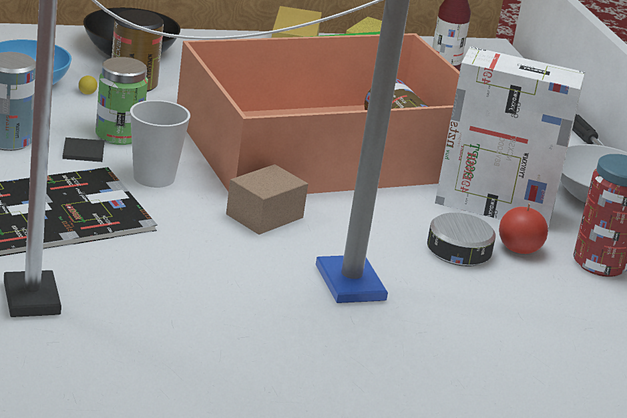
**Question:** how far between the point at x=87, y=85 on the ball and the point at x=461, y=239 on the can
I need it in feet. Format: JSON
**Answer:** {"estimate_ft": 2}

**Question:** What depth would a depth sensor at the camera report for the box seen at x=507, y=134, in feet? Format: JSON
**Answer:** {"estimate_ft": 6}

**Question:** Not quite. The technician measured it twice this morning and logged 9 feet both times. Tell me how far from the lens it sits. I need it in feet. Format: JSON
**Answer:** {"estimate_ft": 9}

